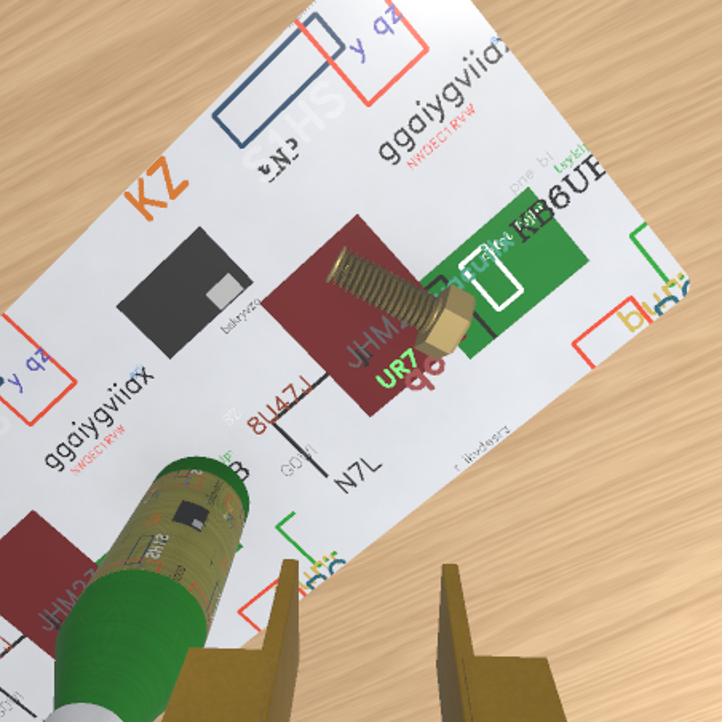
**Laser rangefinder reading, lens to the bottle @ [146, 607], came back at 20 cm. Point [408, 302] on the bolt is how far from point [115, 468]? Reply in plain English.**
I get 13.9 cm.

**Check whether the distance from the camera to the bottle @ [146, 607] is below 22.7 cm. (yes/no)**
Yes

